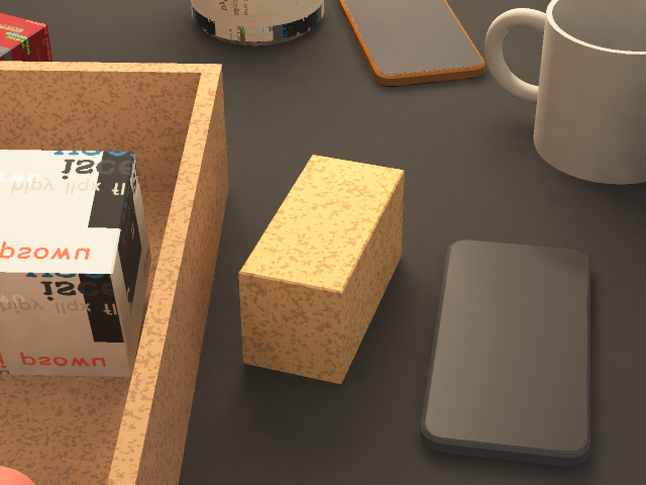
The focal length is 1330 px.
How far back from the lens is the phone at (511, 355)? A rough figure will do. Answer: around 59 centimetres
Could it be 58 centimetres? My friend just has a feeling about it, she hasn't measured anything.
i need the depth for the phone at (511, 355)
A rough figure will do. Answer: around 59 centimetres
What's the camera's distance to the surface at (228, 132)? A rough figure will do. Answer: around 76 centimetres
